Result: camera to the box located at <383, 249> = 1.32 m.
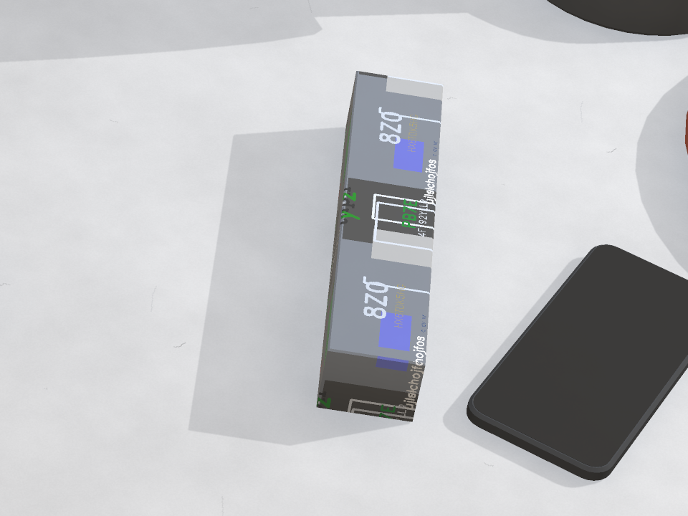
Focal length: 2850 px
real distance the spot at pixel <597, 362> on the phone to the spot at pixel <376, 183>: 0.14 m
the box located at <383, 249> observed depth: 1.32 m
